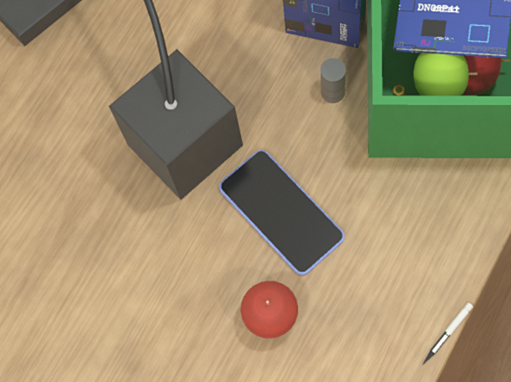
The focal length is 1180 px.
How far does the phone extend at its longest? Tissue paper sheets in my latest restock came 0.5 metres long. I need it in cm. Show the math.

Distance from the camera: about 136.2 cm
Edge pixels: (239, 166), (324, 257)
Apparent span = sqrt((324 - 239)^2 + (257 - 166)^2) = 125 px
Actual span = distance from the camera * apparent span / focal length = 136.2 * 125 / 1180 = 14.4 cm
